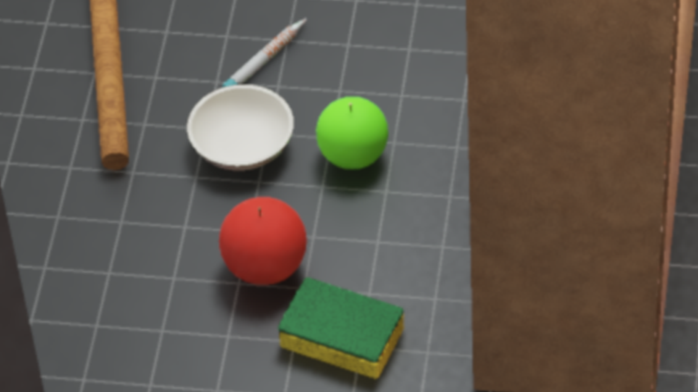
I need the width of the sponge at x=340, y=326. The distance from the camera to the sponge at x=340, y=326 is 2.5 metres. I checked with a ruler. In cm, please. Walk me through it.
Depth = 250.0 cm (as stated)
Edge pixels: (329, 362), (352, 292)
Apparent size = sqrt((352 - 329)^2 + (362 - 292)^2) = 74 px
Focal length ≈ 2880 px
Physical size = depth * apparent size / focal length = 250.0 * 74 / 2880 = 6.4 cm
